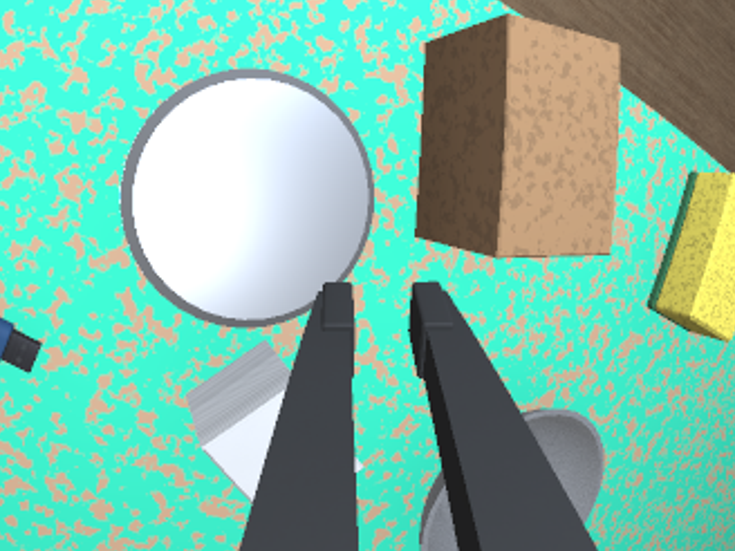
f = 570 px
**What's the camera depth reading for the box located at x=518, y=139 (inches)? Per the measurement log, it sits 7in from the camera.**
7in

